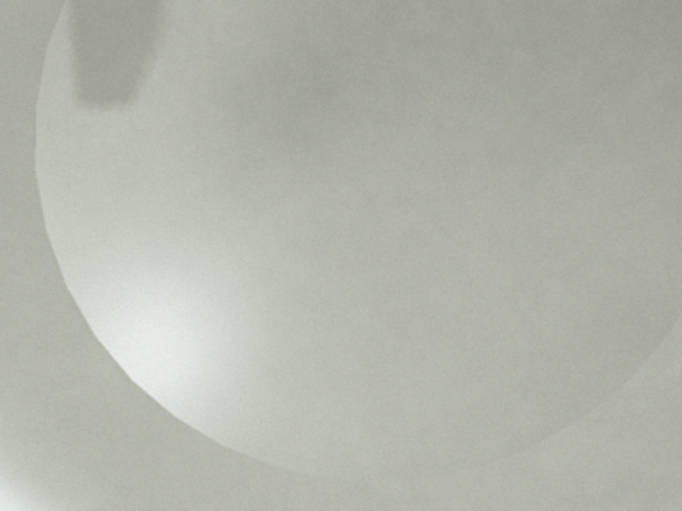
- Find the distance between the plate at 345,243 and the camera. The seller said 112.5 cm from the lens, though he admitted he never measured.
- The plate at 345,243 sits about 19.5 cm away.
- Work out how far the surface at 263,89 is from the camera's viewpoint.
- 18.5 cm, roughly.
